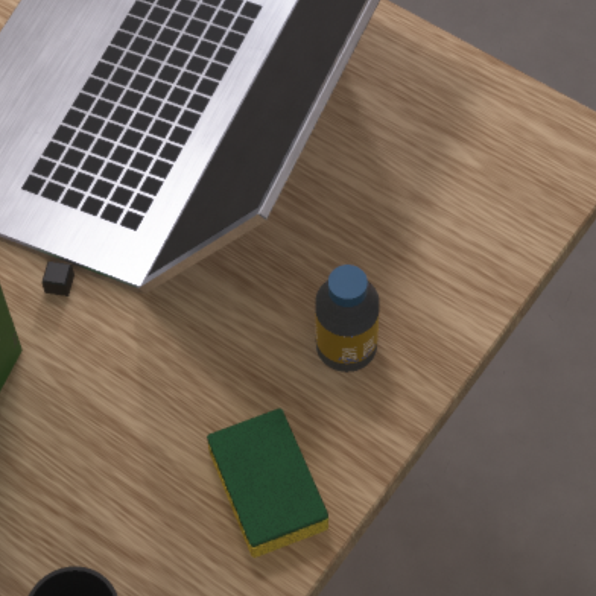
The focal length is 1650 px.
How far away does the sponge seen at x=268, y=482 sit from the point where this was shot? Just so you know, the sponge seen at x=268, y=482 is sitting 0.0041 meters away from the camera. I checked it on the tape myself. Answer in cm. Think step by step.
0.0041 meters can't be right, so I'll go by the picture.
Real size ~ 10.0 cm
Endpoints: (243, 421), (292, 541)
Size in pixels = sqrt((292 - 243)**2 + (541 - 421)**2) = 130 px
Distance from the camera = focal length * real size / size in pixels = 1650 * 10.0 / 130 = 126.9 cm
